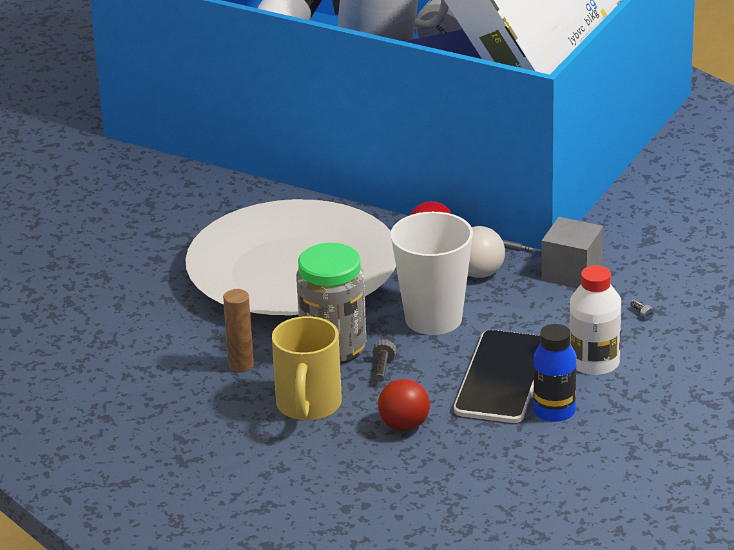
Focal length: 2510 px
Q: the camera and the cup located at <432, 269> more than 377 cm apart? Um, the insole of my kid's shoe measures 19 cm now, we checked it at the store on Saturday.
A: no
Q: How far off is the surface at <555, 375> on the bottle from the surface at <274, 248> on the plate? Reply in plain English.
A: roughly 45 cm
